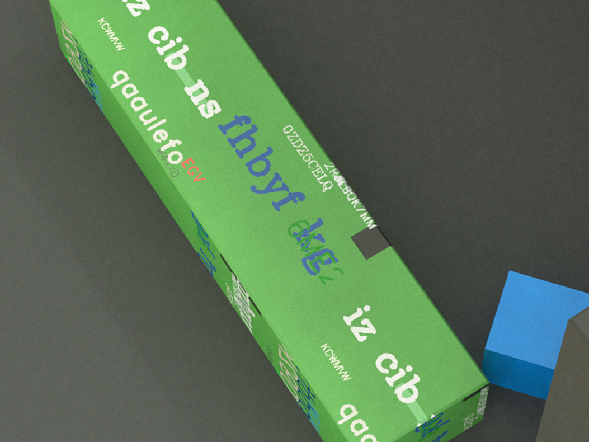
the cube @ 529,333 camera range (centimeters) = 70.2
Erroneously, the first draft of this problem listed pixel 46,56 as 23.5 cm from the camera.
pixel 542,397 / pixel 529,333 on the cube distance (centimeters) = 3.1
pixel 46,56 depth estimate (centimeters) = 78
